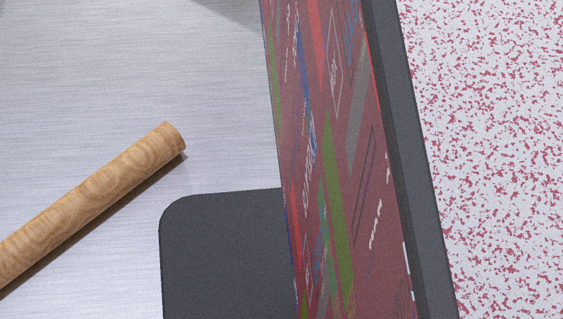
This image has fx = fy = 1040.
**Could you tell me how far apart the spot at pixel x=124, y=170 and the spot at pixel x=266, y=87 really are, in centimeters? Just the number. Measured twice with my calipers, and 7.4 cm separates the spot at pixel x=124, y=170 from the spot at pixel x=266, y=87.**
7.4

